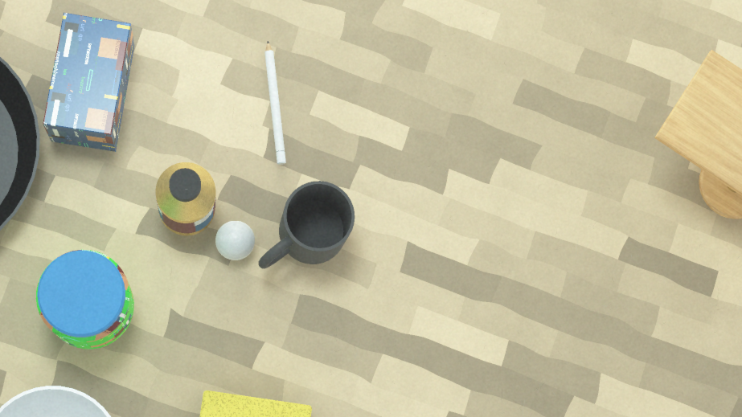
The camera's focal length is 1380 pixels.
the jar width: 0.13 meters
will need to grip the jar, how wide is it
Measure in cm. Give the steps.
Actual span ≈ 13.0 cm (as stated)
There's nothing to calculate: the width is 13.0 cm.
